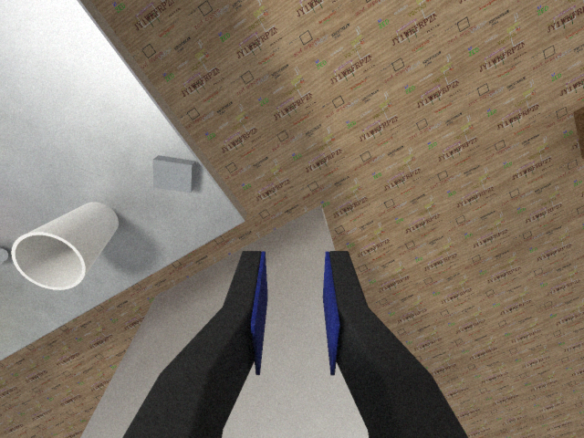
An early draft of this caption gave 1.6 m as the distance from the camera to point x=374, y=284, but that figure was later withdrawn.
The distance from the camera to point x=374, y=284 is 1.38 m.
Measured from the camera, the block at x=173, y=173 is 0.353 m away.
